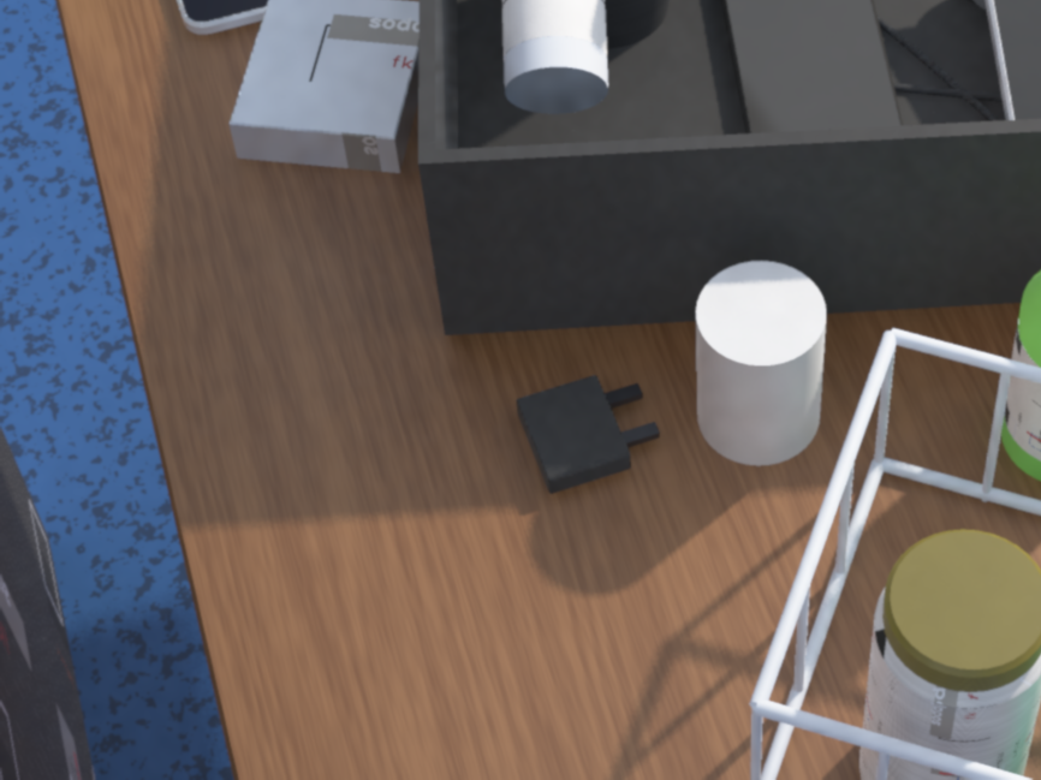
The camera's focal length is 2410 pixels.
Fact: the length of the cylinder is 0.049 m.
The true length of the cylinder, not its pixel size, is 0.049 m.
